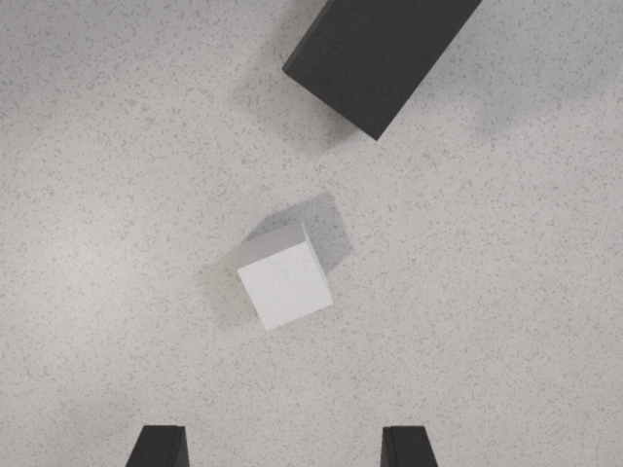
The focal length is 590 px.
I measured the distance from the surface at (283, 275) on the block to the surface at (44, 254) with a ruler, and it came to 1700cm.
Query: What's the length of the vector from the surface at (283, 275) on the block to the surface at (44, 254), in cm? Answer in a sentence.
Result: I think there's been a mix-up: it looks like 10.3cm, not 1700cm.
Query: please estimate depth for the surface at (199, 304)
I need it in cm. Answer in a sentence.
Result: It's about 25.9cm away.
